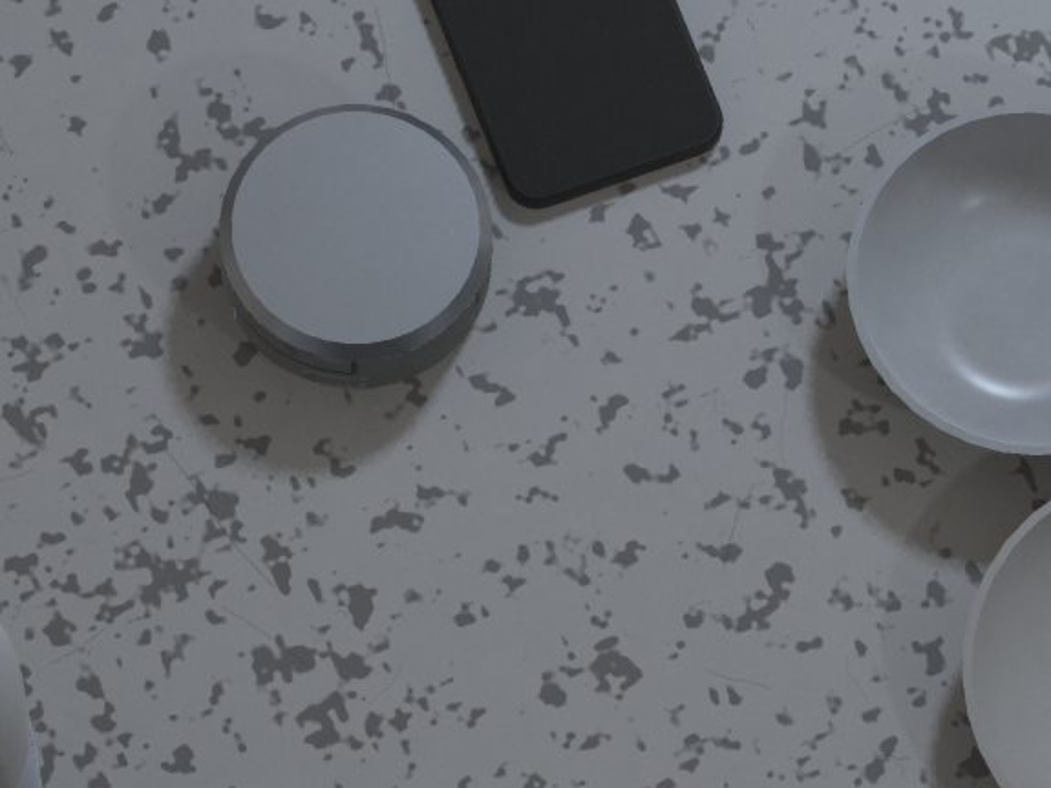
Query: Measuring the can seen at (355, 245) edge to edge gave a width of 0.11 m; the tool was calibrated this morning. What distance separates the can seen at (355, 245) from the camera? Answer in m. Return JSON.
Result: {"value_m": 2.76}
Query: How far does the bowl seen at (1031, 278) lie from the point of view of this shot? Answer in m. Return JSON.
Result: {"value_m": 2.82}
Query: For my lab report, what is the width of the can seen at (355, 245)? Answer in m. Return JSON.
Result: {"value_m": 0.11}
